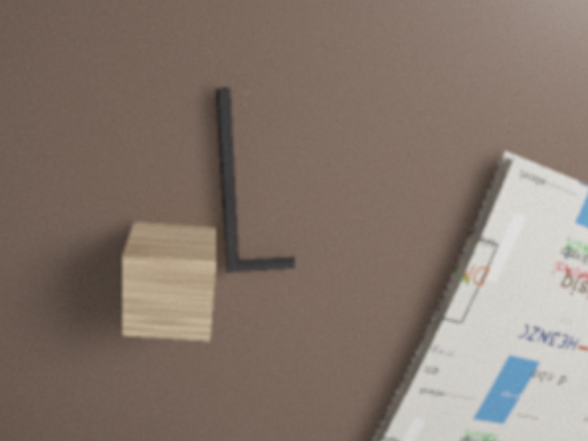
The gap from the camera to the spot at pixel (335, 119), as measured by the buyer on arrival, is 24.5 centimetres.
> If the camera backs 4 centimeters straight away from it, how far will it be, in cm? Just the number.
28.5
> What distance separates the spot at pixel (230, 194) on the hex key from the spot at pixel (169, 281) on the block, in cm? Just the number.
4.6
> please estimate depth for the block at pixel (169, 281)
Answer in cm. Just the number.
22.3
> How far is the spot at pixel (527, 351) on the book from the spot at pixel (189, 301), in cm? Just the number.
17.9
